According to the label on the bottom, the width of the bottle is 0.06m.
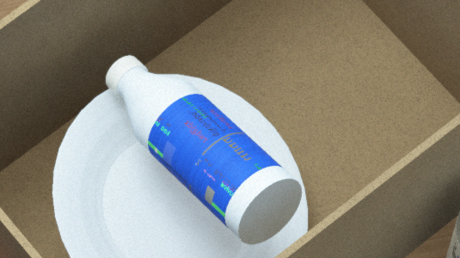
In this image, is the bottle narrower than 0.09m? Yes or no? yes
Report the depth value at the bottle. The camera is 1.55m from the bottle.
